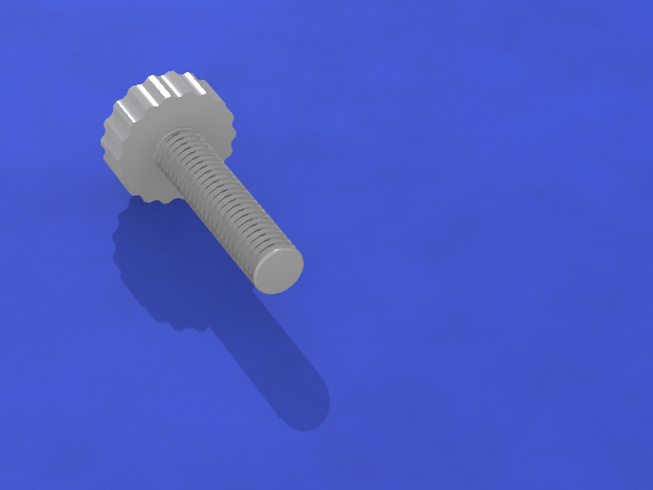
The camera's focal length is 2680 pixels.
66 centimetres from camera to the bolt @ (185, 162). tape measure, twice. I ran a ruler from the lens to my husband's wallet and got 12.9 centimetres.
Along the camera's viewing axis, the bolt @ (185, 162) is 66 centimetres out.
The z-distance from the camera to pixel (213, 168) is 65.7 centimetres.
